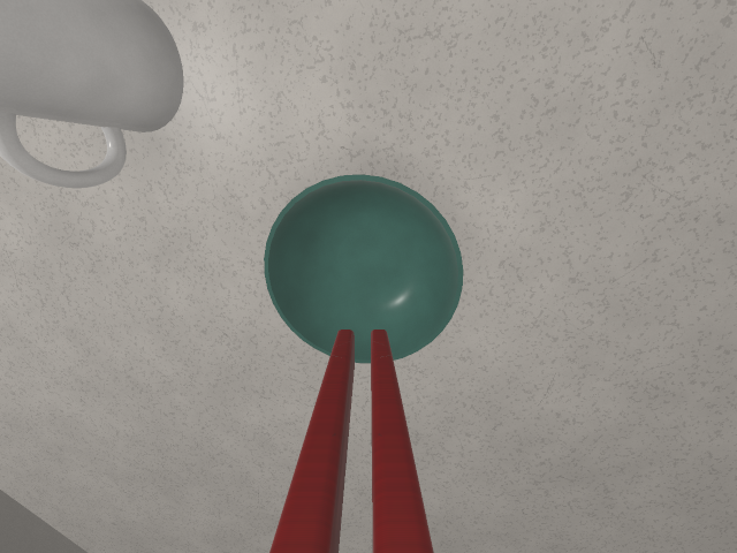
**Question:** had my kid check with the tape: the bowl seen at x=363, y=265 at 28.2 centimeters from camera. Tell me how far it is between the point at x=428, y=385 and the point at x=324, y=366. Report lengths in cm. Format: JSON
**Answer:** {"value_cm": 12.6}

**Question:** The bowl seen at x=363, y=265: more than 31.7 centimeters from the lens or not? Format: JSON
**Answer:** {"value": false}

